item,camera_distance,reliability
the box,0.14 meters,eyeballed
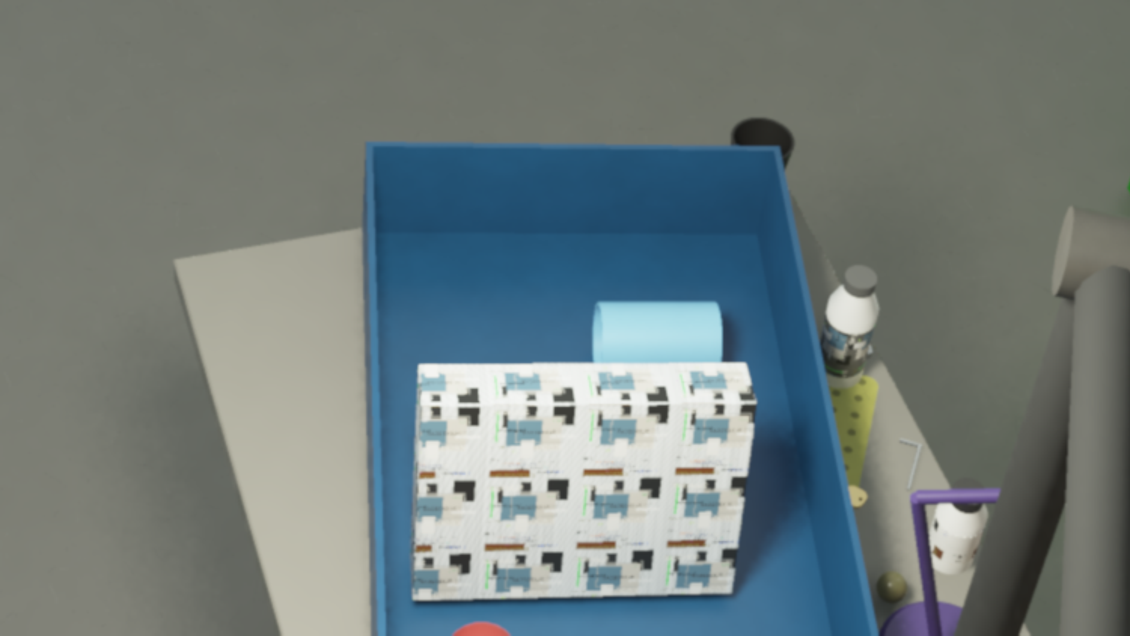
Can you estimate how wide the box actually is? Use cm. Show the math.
Depth ≈ 197.5 cm
Endpoints: (412, 482), (745, 479)
Size in pixels = √((745 − 412)² + (482 − 479)²) = 333 px
Focal length ≈ 2380 px
Actual size = depth × size in pixels / focal length = 197.5 × 333 / 2380 = 27.6 cm
